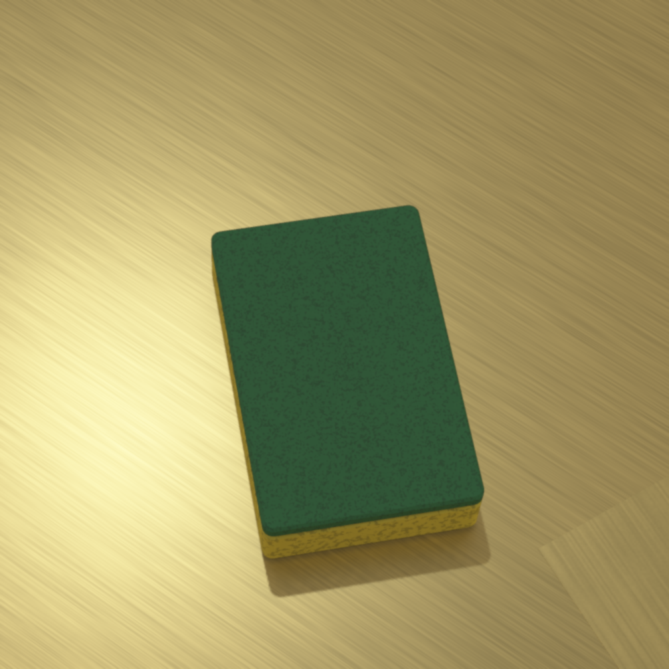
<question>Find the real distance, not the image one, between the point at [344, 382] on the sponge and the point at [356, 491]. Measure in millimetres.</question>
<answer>40 mm</answer>
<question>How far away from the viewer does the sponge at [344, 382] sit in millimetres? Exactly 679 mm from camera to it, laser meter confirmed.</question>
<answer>679 mm</answer>
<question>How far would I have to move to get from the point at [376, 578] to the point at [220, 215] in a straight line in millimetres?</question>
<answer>150 mm</answer>
